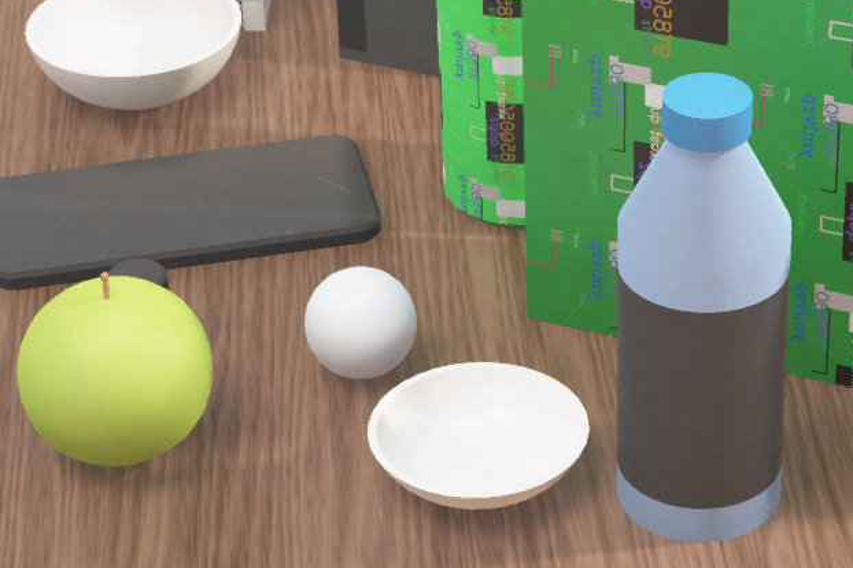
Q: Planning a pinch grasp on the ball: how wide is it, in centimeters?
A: 4.2 centimeters.
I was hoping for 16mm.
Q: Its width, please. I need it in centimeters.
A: 4.2 centimeters.
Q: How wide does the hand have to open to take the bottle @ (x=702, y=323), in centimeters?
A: 5.8 centimeters.
